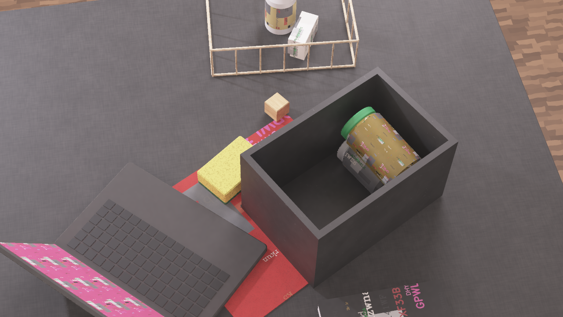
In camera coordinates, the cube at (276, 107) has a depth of 1.78 meters.
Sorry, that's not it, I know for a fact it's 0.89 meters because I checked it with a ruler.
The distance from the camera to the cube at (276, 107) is 0.89 meters.
